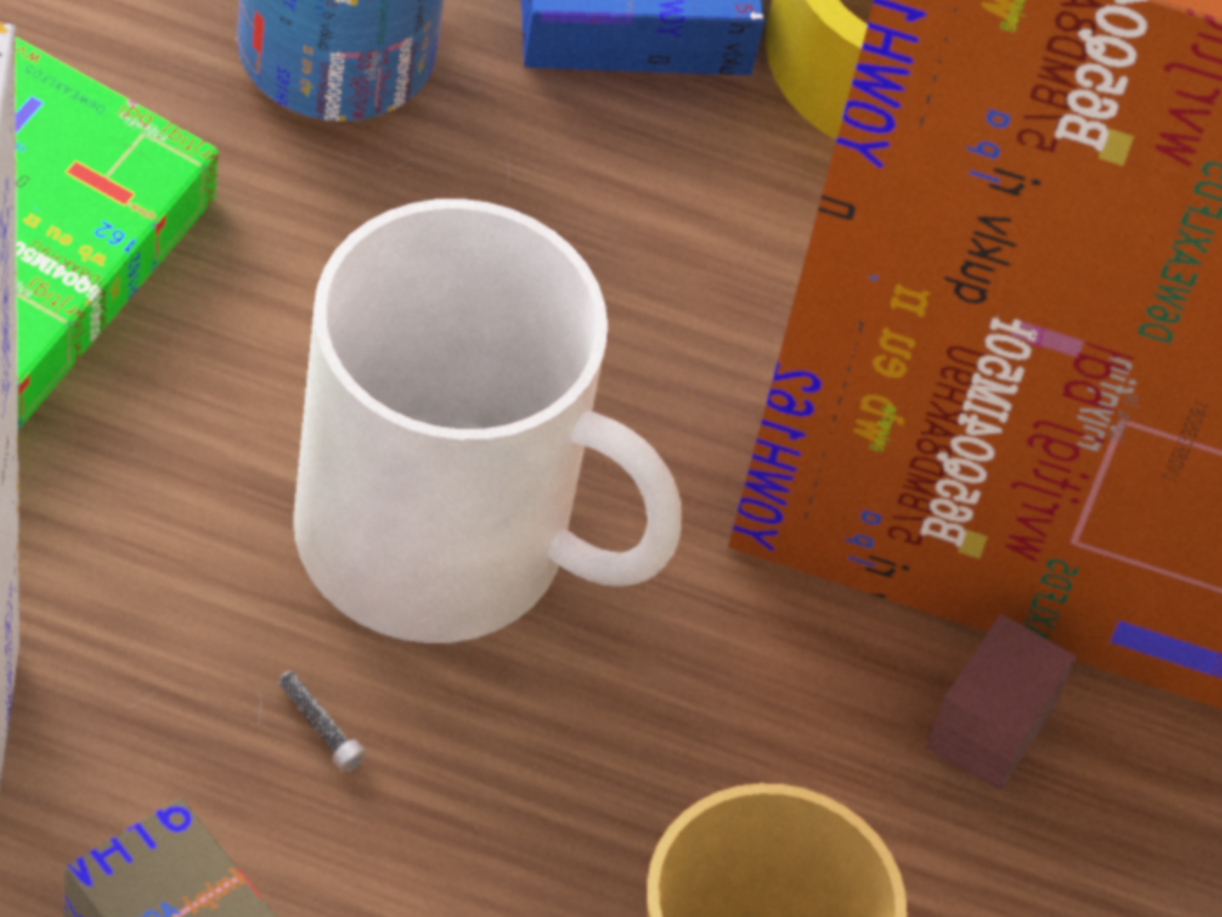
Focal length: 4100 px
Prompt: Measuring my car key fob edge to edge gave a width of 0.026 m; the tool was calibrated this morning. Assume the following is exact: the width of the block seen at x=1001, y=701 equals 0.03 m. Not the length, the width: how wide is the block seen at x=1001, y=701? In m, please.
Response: 0.03

